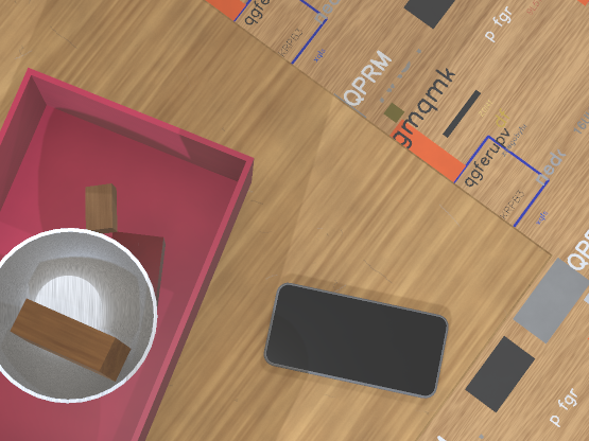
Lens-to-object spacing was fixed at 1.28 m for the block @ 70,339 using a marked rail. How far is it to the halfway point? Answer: 0.64 m
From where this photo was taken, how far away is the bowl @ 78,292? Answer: approx. 1.34 m
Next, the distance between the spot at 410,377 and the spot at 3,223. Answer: approx. 0.38 m
